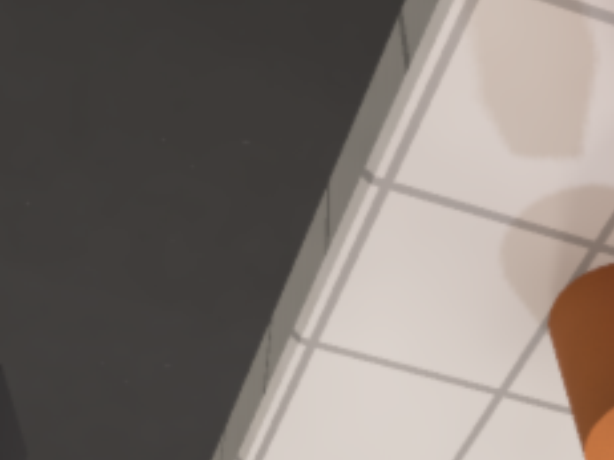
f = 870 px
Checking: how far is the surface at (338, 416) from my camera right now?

The surface at (338, 416) has a depth from the camera of 0.213 meters.

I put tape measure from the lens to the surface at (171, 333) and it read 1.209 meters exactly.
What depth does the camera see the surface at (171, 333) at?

The range from the camera to the surface at (171, 333) is 1.209 meters.

